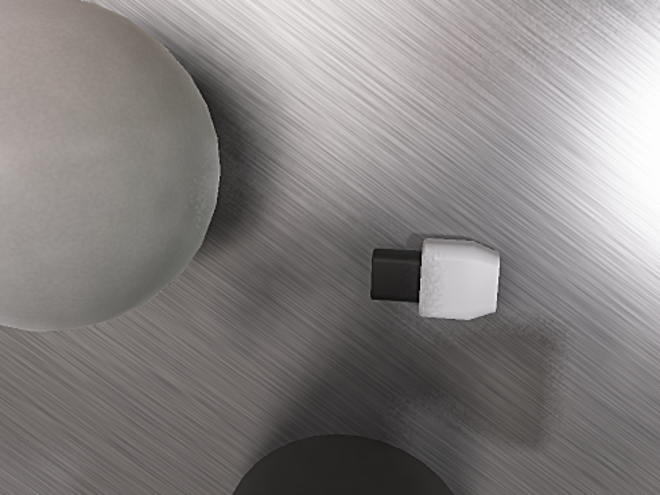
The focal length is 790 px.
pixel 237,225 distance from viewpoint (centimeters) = 19.5
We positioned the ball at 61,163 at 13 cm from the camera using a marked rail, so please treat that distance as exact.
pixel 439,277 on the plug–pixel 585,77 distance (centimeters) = 5.4
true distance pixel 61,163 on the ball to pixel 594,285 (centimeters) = 11.9
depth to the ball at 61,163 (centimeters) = 13
